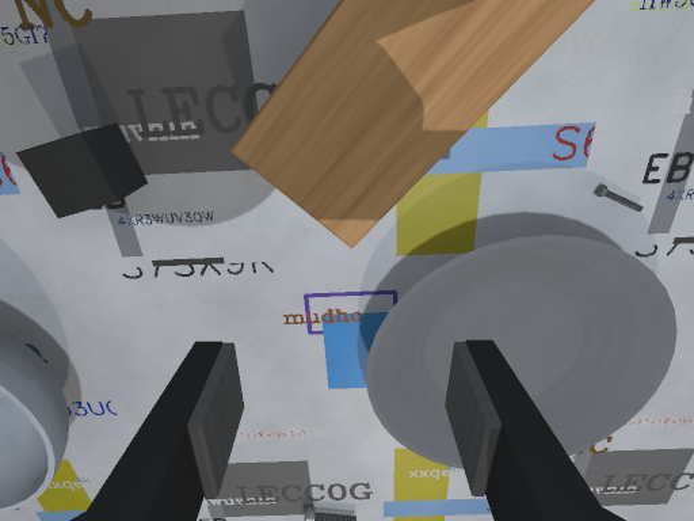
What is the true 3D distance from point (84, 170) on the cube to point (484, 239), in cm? 16.8 cm.
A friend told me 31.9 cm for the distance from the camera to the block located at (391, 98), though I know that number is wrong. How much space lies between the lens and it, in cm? 12.8 cm.
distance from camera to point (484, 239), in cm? 18.6 cm.
